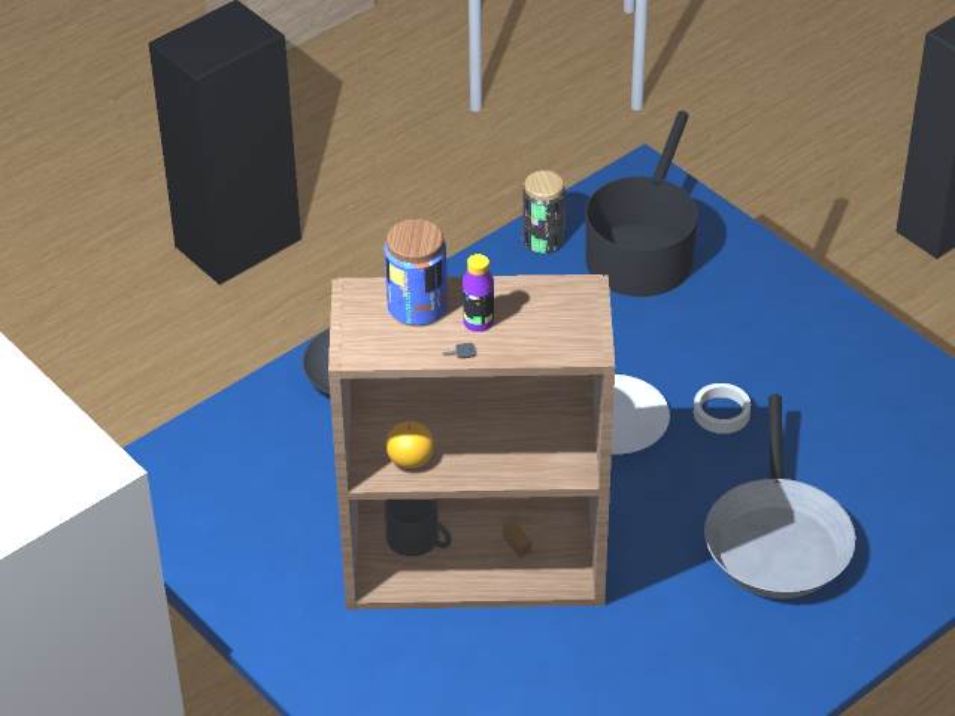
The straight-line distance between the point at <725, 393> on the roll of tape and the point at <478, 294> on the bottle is 0.8 metres.
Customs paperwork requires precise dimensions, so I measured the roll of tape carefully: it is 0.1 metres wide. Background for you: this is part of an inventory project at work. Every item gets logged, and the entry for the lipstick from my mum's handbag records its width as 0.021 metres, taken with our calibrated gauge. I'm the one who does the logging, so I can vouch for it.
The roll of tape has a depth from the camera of 4.2 metres.
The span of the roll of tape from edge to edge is 0.1 metres.
